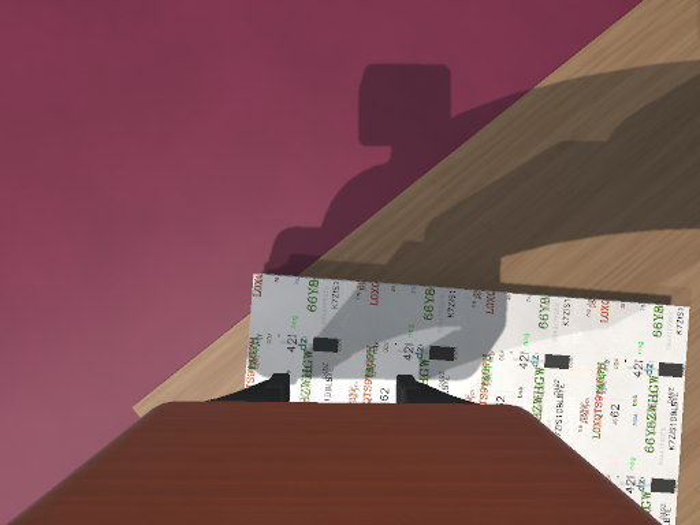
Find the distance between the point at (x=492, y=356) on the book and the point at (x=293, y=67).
I get 18.8 cm.
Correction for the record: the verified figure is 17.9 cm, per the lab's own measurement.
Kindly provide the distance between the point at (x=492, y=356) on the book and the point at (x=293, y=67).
The answer is 17.9 cm.
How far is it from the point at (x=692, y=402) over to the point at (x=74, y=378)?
32.4 cm
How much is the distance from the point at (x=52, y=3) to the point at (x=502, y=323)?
It comes to 28.3 cm.
